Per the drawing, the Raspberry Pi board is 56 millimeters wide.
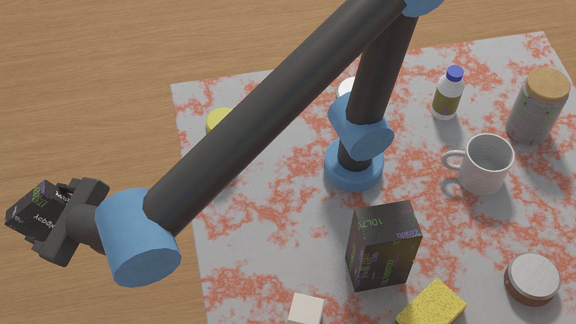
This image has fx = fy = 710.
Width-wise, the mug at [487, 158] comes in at 109 millimeters.
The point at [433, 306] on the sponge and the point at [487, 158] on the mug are 332 millimeters apart.
